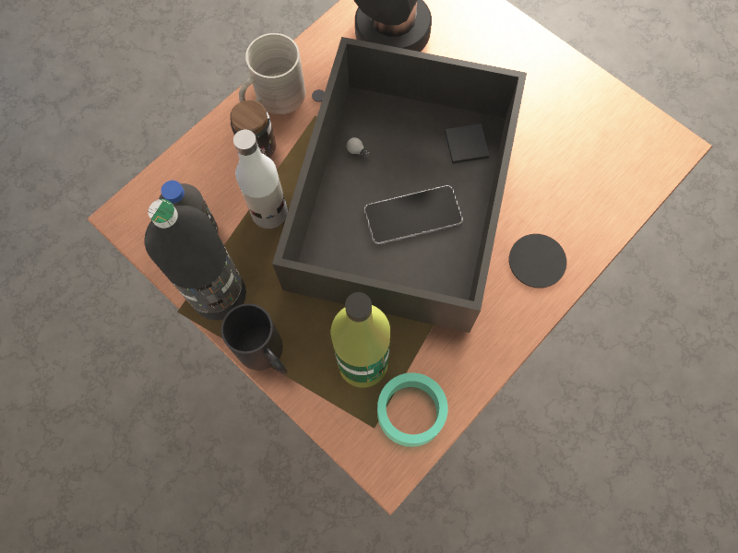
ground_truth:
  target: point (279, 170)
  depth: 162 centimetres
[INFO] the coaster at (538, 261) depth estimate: 153 centimetres
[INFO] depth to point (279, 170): 162 centimetres
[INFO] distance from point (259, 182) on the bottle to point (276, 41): 41 centimetres
